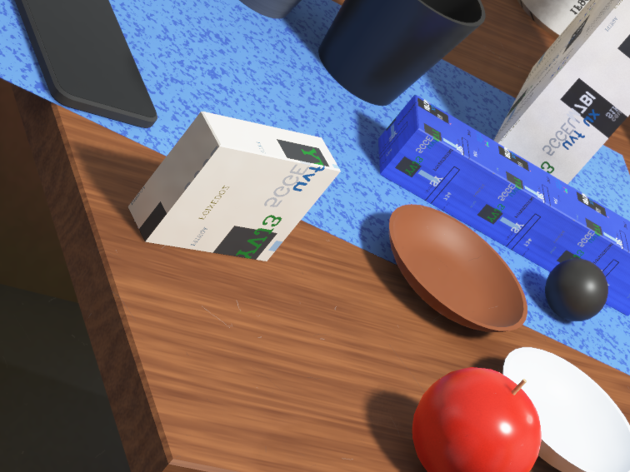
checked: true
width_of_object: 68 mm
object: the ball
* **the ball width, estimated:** 68 mm
